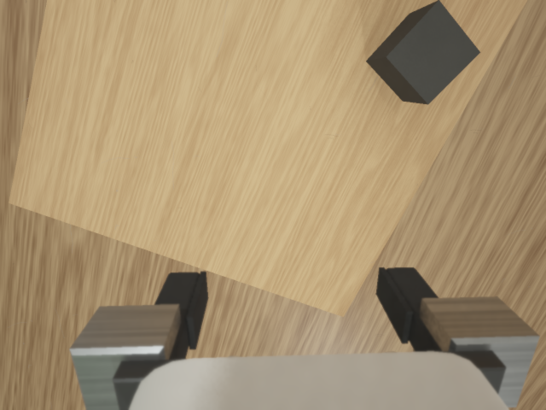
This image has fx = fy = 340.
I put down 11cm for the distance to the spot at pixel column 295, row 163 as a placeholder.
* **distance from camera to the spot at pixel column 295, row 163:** 24.2cm
